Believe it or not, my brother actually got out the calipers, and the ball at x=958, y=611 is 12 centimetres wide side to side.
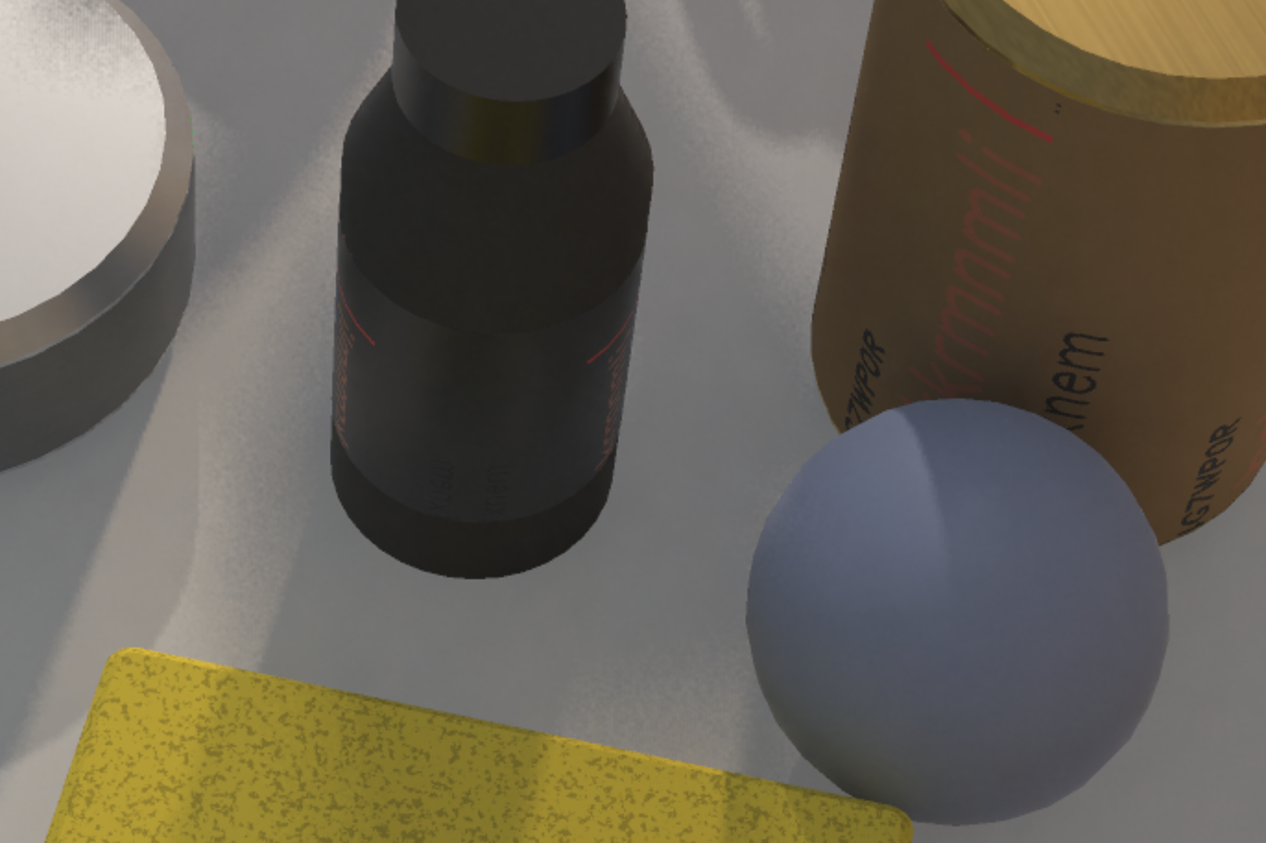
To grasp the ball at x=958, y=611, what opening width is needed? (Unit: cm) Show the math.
Real span = 12.0 cm (your figure)
So the width is 12.0 cm.
